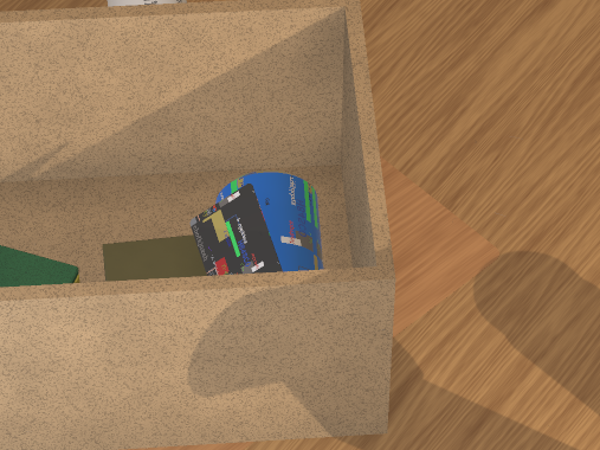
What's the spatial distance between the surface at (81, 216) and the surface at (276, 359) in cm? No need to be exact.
Approximately 26 cm
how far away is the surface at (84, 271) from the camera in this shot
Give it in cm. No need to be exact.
Approximately 179 cm
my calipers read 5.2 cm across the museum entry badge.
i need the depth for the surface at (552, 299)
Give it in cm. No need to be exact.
Approximately 178 cm
